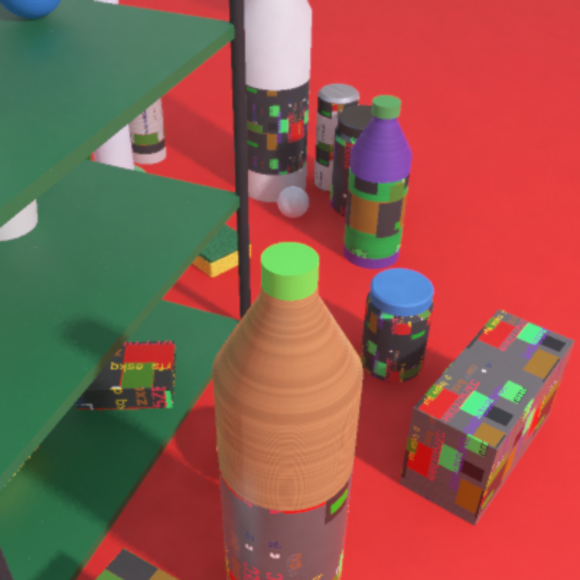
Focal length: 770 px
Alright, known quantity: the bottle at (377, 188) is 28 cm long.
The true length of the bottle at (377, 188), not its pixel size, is 28 cm.
